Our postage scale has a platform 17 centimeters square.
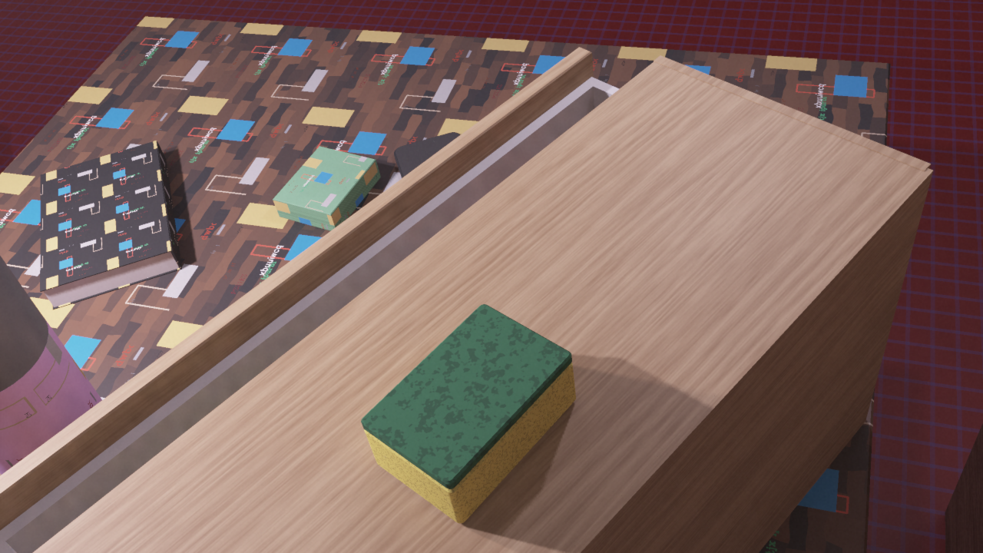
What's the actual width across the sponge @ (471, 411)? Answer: Around 6 centimeters.
